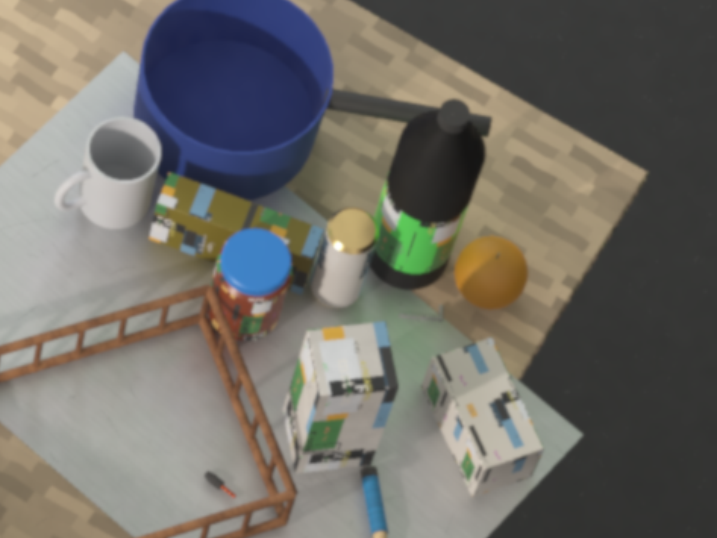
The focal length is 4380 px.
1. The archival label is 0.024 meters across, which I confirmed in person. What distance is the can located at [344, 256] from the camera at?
4.41 meters.
